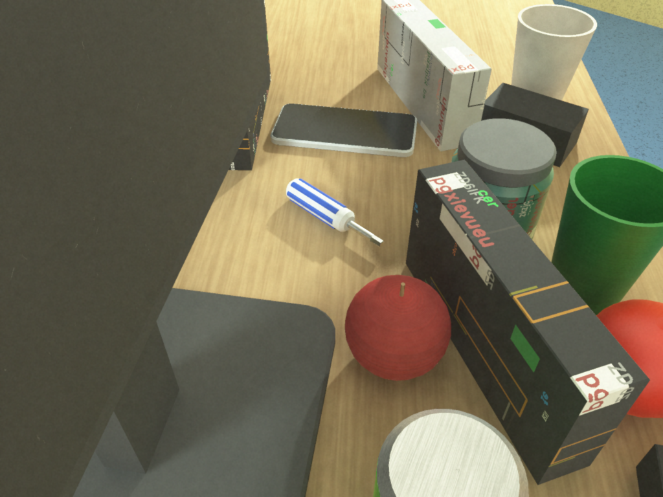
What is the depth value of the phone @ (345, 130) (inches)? 22.7
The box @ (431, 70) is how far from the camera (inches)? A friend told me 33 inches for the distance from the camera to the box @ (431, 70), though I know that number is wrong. 21.5
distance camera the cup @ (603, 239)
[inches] 14.1
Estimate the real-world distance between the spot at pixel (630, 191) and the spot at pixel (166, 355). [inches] 12.7
